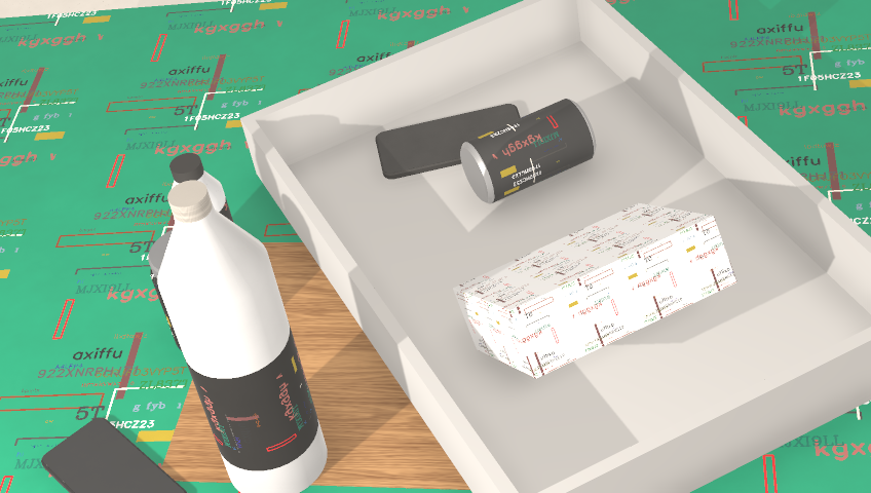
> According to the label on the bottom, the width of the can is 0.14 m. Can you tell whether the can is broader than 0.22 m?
No.
